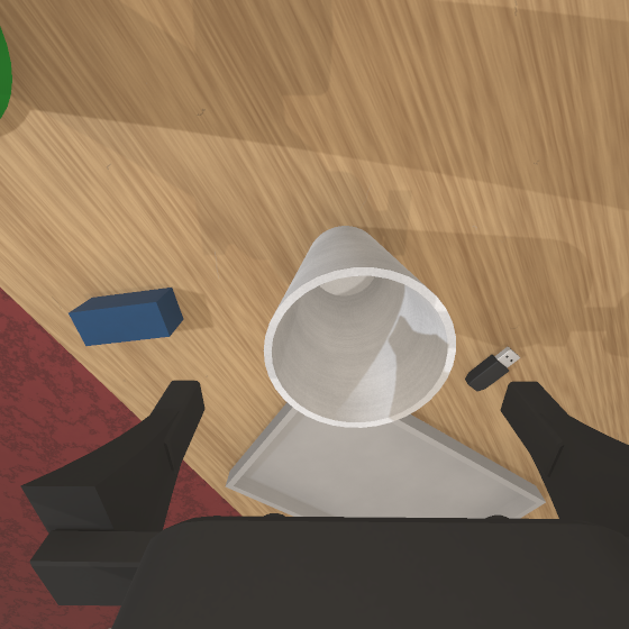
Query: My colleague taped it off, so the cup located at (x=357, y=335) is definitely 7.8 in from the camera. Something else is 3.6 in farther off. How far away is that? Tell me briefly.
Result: Going by the figure you gave, it's 11.4 in.
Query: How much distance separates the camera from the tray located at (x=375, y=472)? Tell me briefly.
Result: Relative to the camera, the tray located at (x=375, y=472) sits at a depth of 12.8 in.
